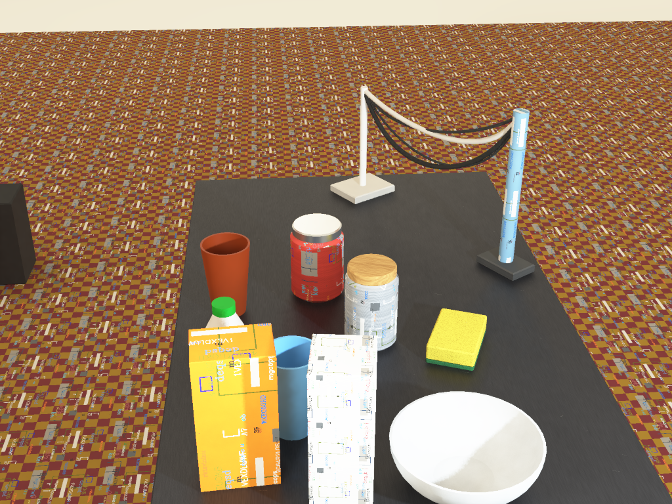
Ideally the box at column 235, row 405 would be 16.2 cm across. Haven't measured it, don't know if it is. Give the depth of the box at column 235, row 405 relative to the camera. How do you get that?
Physical size ≈ 9.1 cm
Endpoints: (194, 410), (277, 403)
Apparent size = √((277 − 194)² + (410 − 403)²) = 83 px
Focal length ≈ 900 px
Depth = focal length × physical size ÷ apparent size = 900 × 9.1 ÷ 83 = 98.7 cm
